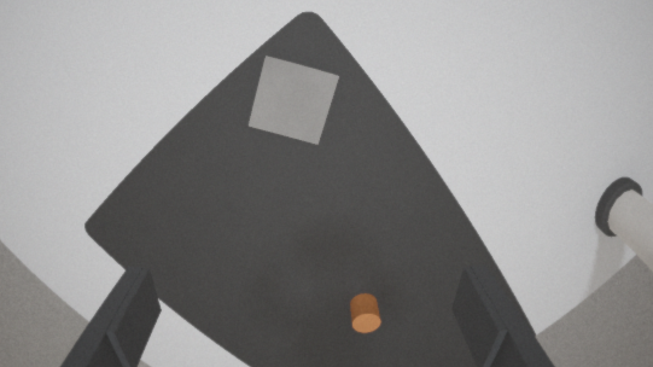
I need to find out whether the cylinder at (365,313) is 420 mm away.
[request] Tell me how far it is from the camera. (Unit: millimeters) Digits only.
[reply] 431
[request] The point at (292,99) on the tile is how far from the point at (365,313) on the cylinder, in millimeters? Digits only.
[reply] 268
